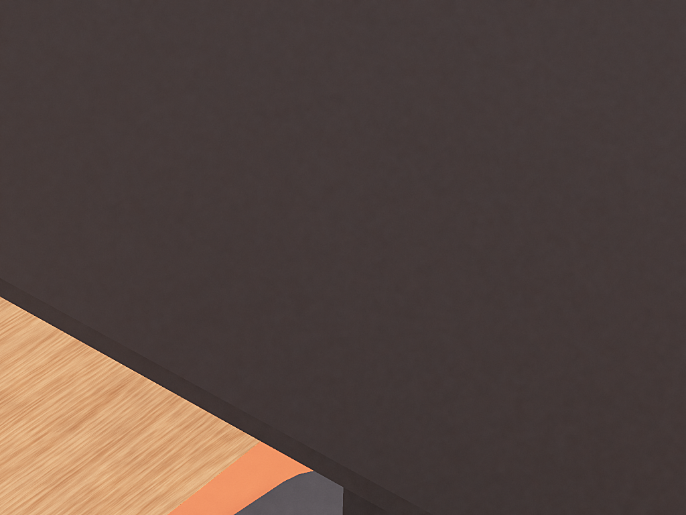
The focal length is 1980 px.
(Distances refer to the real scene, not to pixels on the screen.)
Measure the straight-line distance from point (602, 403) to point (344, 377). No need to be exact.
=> About 12 cm, straight-line.
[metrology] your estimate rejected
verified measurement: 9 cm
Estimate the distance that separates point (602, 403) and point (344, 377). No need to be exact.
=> 9 cm
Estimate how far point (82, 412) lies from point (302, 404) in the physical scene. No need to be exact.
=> It comes to 100 cm.
